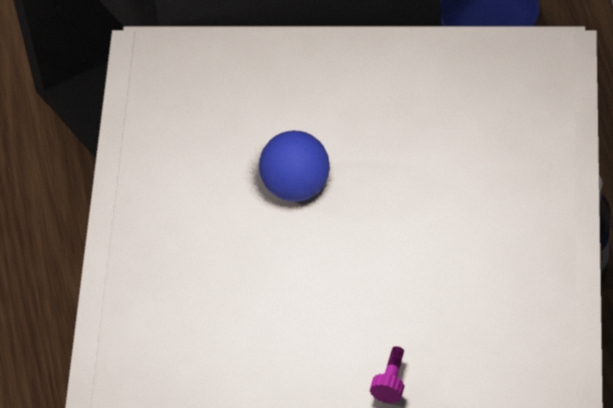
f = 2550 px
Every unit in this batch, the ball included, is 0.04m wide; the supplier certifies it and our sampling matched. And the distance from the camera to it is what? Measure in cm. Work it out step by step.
True span ≈ 4.0 cm (as stated)
Edge pixels: (258, 165), (329, 165)
Span in the image = 329 - 258 = 71 px
Distance = focal length · true span / span in the image = 2550 · 4.0 / 71 = 143.7 cm
